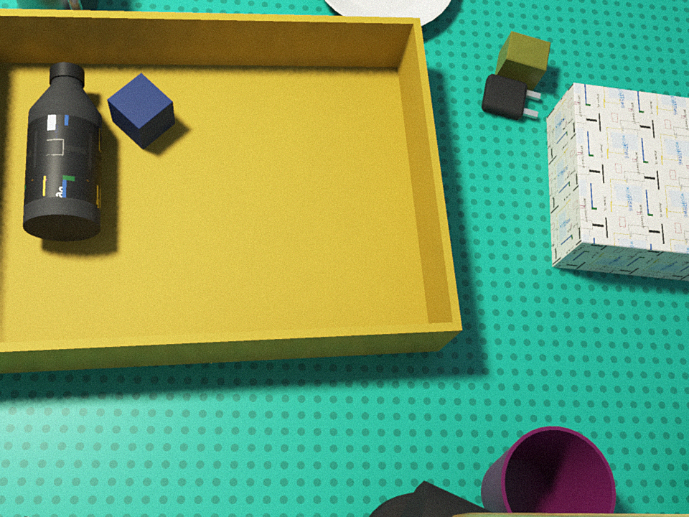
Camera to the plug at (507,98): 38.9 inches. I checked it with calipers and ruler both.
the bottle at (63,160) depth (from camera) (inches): 31.9
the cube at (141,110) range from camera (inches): 34.3
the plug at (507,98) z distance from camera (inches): 38.9
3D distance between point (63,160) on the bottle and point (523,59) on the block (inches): 21.5
